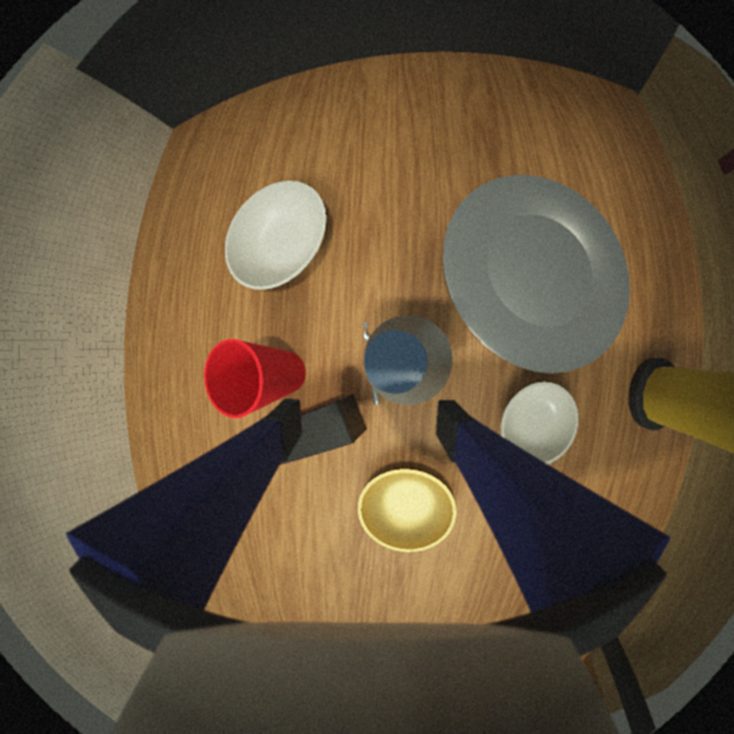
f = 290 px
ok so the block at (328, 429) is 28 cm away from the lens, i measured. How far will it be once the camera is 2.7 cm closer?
25.3 cm
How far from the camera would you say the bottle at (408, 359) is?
13.4 cm
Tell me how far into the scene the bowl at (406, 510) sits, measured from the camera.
32 cm
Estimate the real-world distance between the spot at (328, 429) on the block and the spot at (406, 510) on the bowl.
14.8 cm
